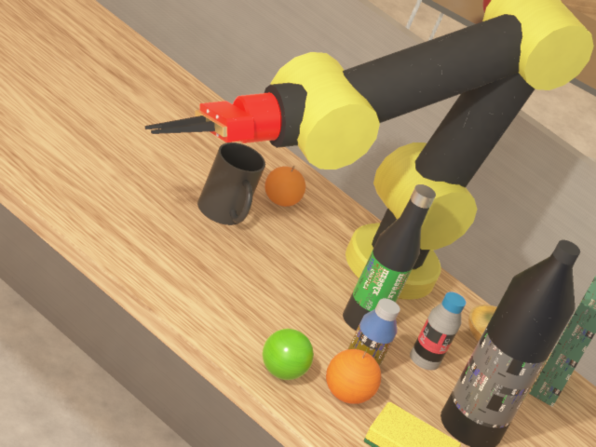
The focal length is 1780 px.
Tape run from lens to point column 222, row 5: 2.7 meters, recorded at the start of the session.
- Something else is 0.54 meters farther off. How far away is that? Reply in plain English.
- It works out to 3.24 meters.
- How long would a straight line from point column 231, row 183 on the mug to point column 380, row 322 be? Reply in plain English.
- Going straight from point column 231, row 183 on the mug to point column 380, row 322 covers 0.28 meters.
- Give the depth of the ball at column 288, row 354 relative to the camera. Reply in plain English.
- The ball at column 288, row 354 sits 1.94 meters from the camera.
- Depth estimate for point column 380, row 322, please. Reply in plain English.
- The z-distance from the camera to point column 380, row 322 is 1.99 meters.
